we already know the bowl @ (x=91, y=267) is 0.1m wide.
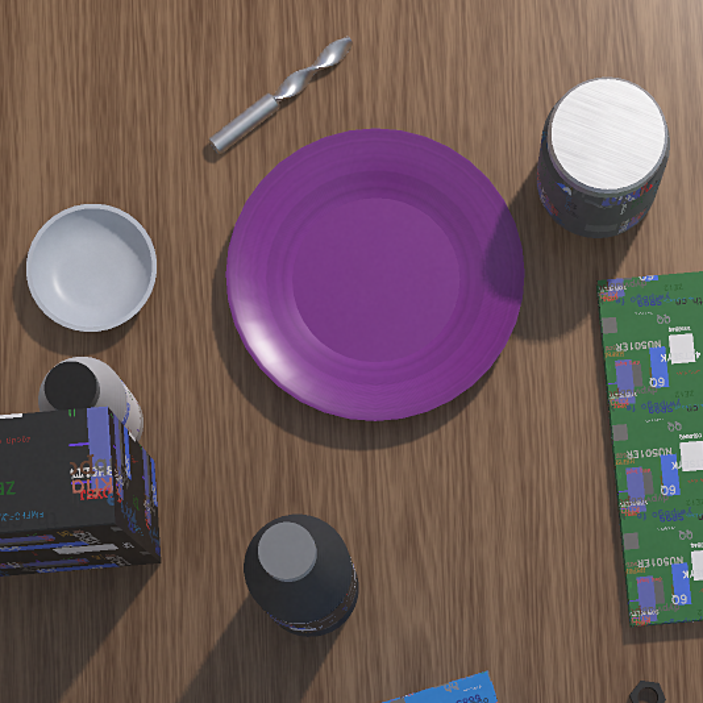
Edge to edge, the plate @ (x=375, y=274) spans 0.23m.
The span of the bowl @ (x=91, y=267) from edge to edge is 0.1m.
